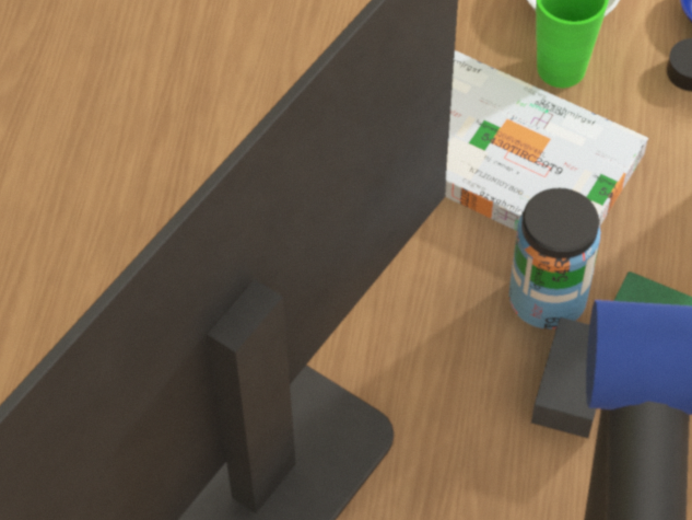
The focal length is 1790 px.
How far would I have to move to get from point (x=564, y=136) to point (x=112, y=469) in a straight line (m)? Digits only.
0.61
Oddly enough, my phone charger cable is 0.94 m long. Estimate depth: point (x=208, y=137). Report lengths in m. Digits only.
1.68
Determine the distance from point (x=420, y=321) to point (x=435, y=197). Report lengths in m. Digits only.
0.12
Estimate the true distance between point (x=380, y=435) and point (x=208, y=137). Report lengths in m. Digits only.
0.35
